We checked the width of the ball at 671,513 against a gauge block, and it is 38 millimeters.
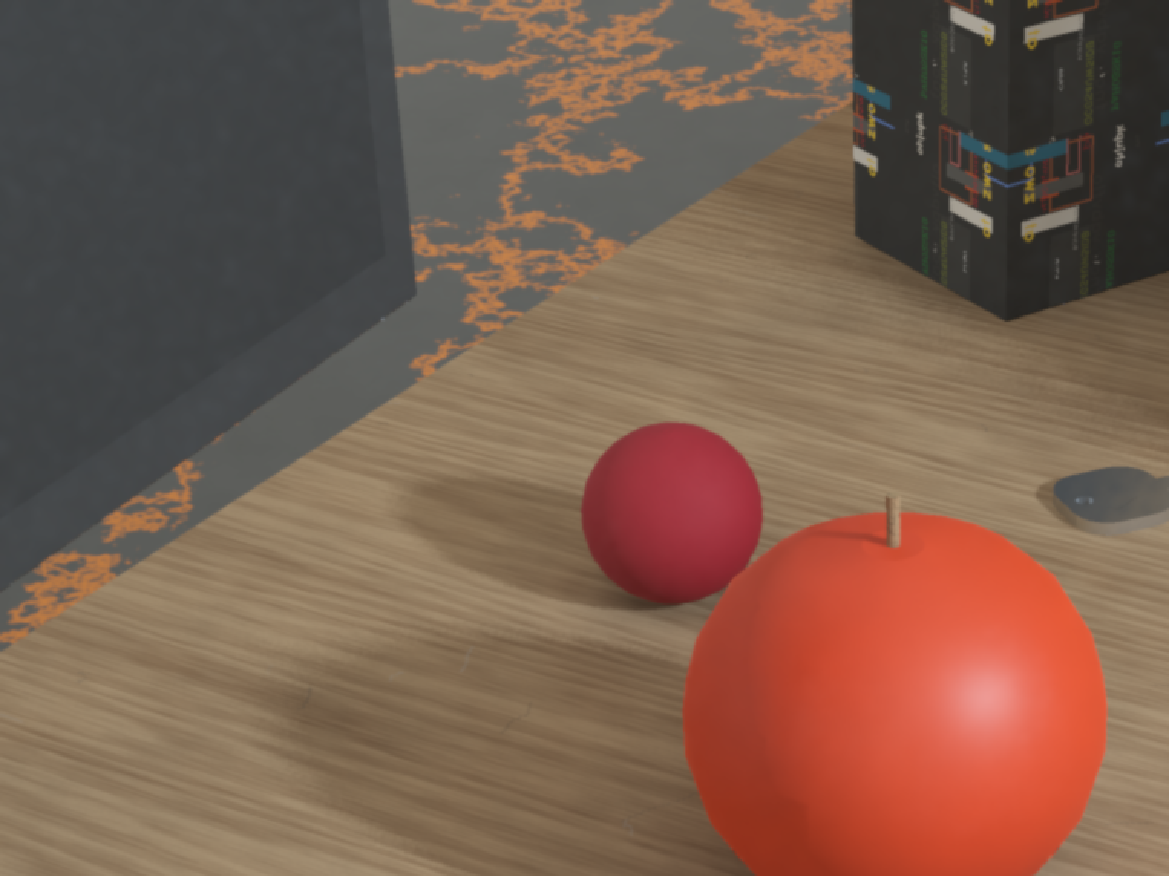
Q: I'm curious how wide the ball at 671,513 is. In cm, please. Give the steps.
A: True span = 3.8 cm, as given
No estimate is needed, so the answer is 3.8 cm.
